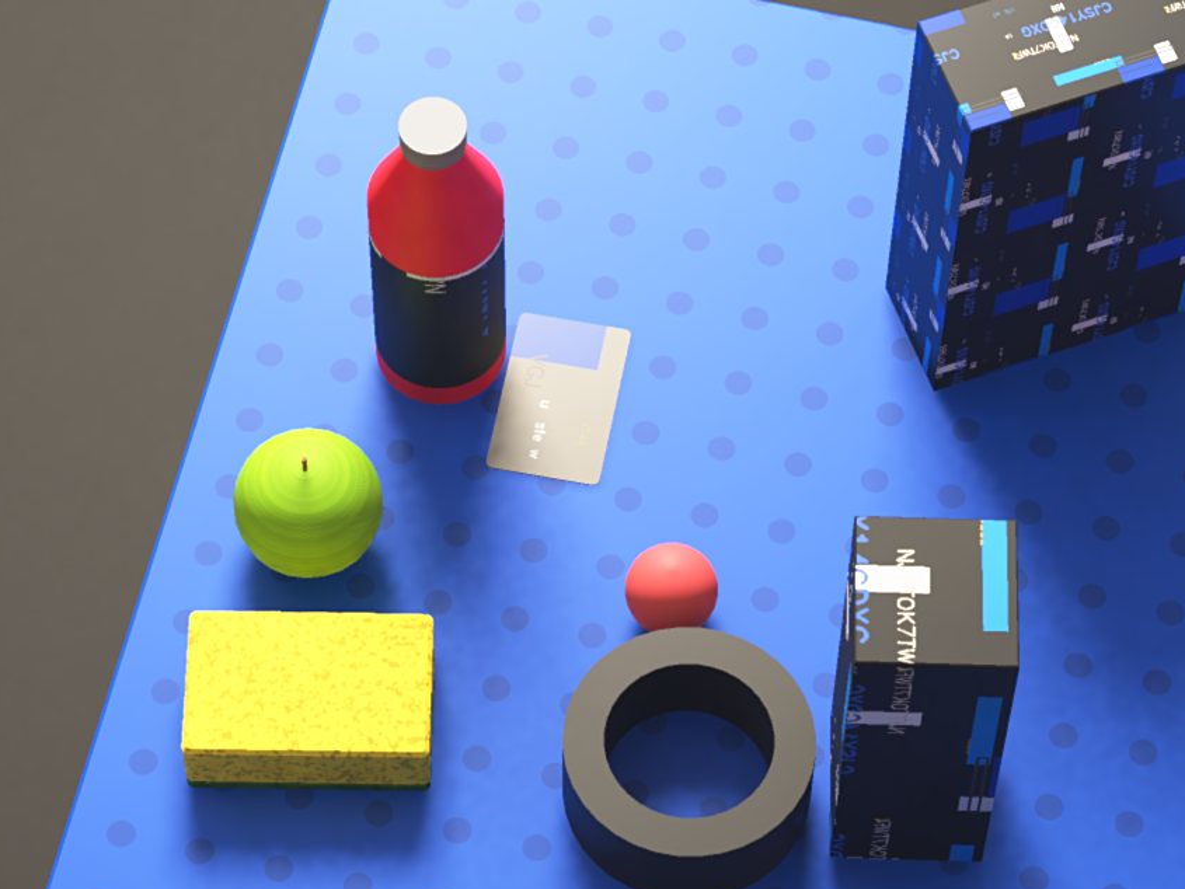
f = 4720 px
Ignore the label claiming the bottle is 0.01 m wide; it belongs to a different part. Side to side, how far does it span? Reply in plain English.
About 0.06 m across.

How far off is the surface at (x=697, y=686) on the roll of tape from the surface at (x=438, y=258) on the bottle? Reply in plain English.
Roughly 0.23 m in a straight line.

